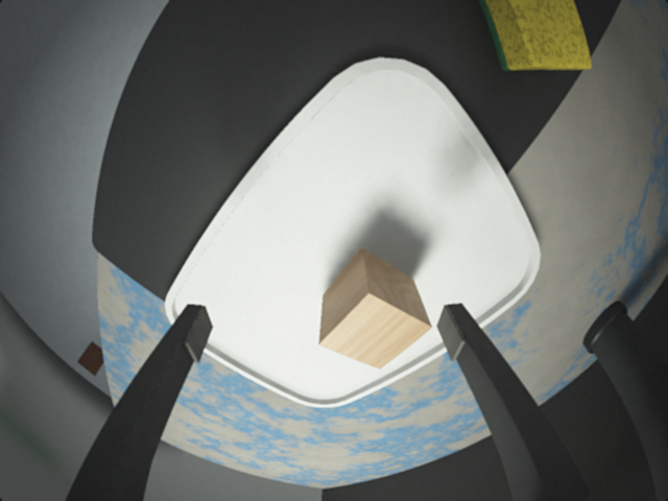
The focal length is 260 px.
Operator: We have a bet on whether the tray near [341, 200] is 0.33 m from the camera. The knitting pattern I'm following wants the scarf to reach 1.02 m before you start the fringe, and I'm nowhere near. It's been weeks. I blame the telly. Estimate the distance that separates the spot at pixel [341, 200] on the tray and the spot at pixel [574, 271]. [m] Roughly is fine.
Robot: about 0.24 m
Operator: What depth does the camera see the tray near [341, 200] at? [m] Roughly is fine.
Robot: about 0.15 m
